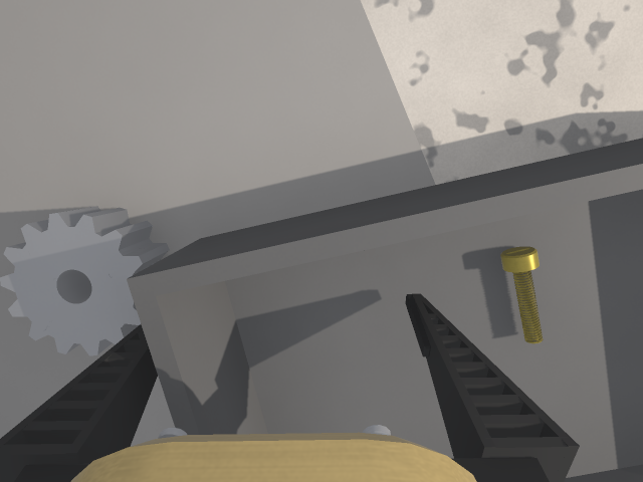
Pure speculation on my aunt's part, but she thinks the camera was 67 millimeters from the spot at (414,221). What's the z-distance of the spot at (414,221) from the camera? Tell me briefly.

The spot at (414,221) is at a depth of 89 millimeters.

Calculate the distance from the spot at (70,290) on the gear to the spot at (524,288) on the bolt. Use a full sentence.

A string stretched from the spot at (70,290) on the gear to the spot at (524,288) on the bolt would measure 154 millimeters.

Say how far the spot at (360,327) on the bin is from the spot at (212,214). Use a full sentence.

Between the spot at (360,327) on the bin and the spot at (212,214), the distance is 69 millimeters.

